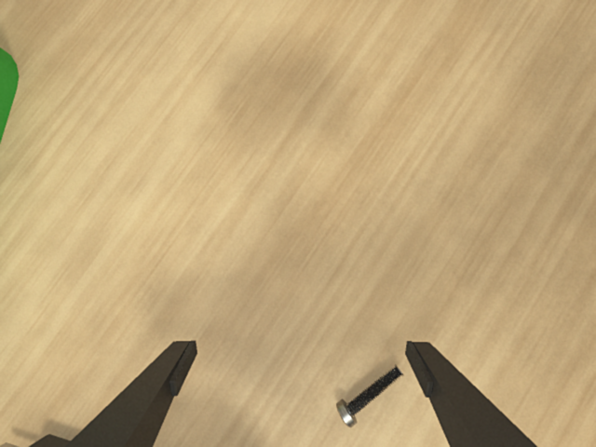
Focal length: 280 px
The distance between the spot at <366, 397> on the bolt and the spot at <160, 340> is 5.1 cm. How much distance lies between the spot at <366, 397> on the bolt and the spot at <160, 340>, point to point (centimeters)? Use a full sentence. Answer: From the spot at <366, 397> on the bolt to the spot at <160, 340> it is 5.1cm.
